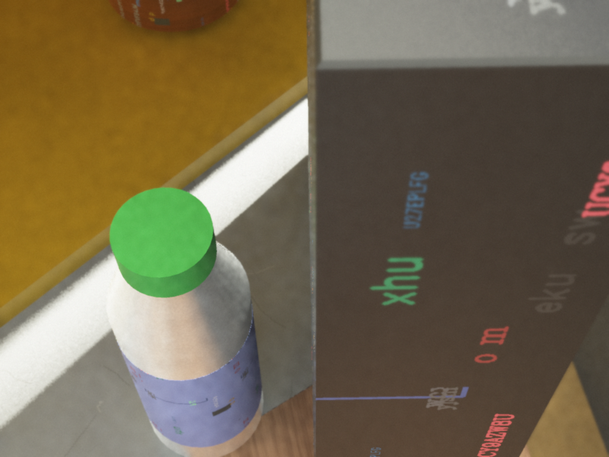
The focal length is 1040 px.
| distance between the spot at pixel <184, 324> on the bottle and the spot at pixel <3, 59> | 0.236 m |
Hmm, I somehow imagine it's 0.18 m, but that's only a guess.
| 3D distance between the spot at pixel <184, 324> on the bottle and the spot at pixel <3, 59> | 0.236 m |
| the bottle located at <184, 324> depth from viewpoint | 0.315 m |
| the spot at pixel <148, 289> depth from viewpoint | 0.3 m |
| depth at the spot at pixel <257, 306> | 0.443 m |
